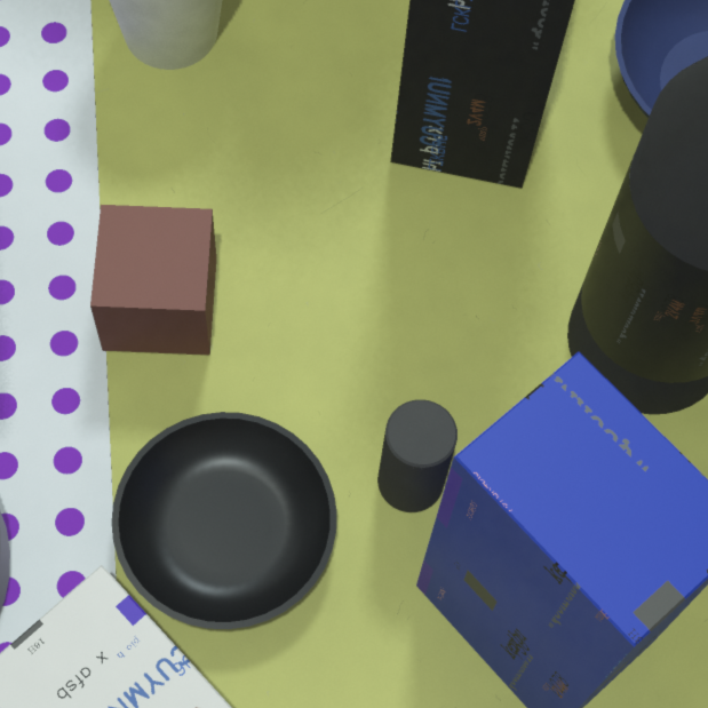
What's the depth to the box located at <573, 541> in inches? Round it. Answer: approx. 21 inches
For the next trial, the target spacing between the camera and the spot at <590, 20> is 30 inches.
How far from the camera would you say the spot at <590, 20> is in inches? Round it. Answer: approx. 33 inches
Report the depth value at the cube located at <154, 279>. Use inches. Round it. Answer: approx. 28 inches
